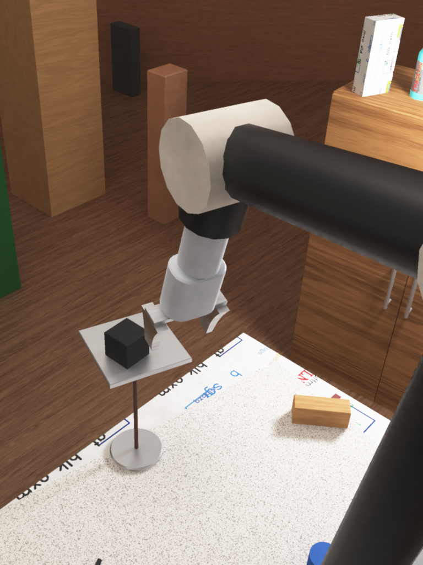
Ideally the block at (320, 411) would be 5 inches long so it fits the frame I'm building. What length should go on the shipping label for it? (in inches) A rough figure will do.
~4 inches

